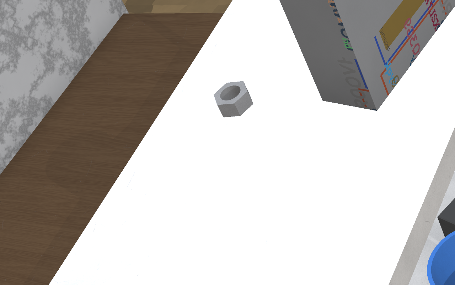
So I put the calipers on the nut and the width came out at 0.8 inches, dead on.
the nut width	0.8 inches
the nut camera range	26.1 inches
